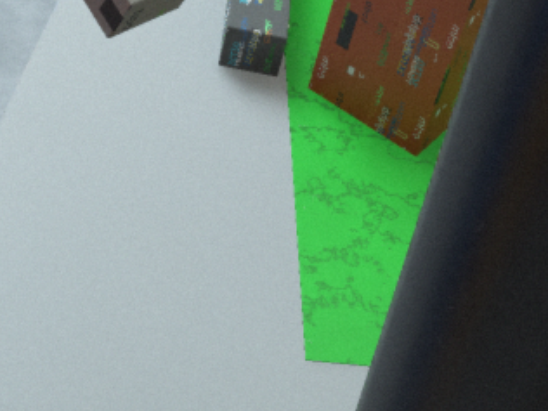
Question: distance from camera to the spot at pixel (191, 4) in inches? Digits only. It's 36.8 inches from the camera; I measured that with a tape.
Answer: 36.8

